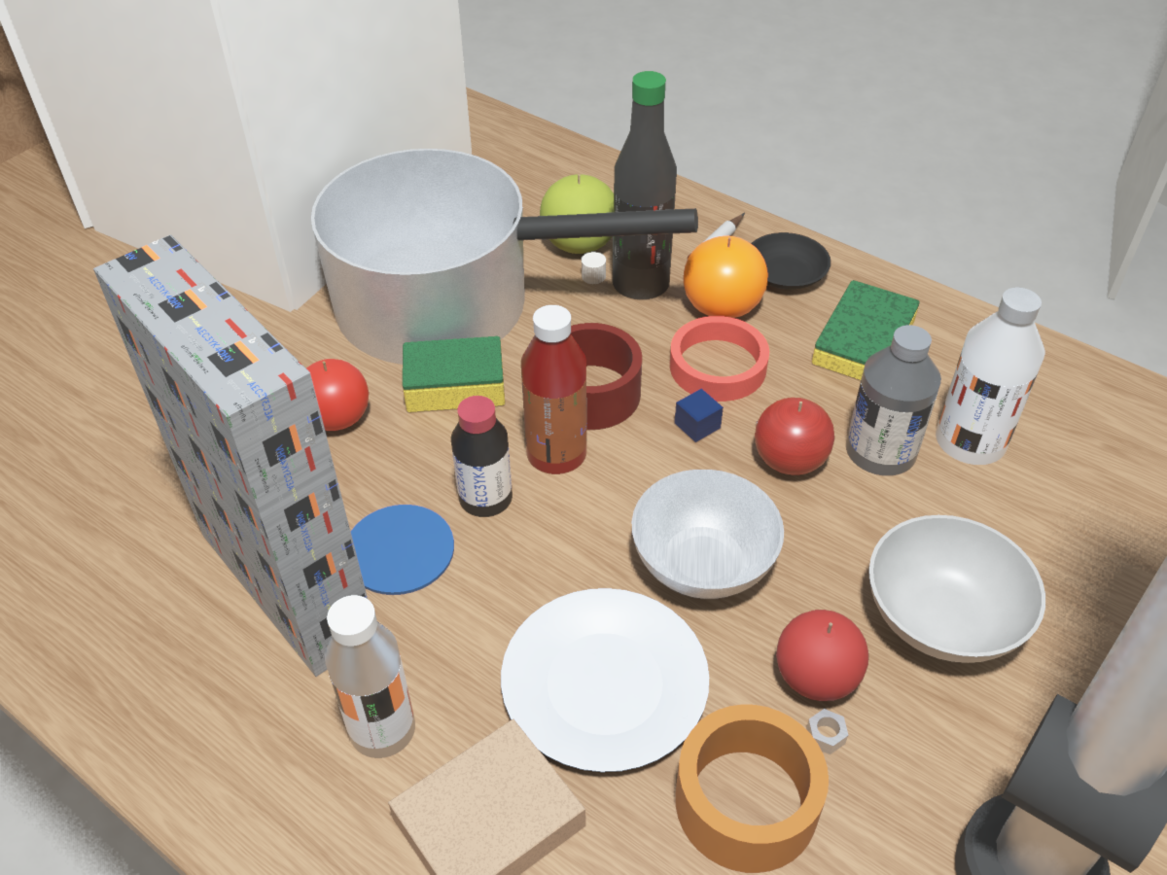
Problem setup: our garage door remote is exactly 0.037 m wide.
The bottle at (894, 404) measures 0.062 m across.
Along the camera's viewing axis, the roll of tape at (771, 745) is 0.801 m out.
